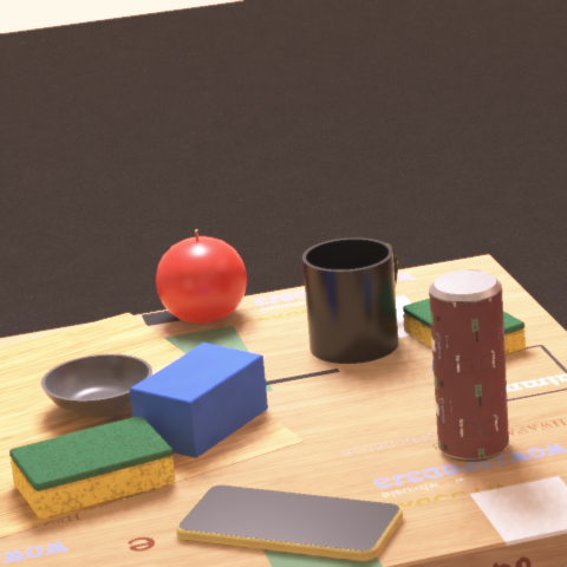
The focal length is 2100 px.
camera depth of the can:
1.51 m
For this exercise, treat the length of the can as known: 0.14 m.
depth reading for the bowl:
1.7 m
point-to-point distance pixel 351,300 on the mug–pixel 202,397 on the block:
0.18 m
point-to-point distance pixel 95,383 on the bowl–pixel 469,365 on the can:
0.35 m
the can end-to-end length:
0.14 m
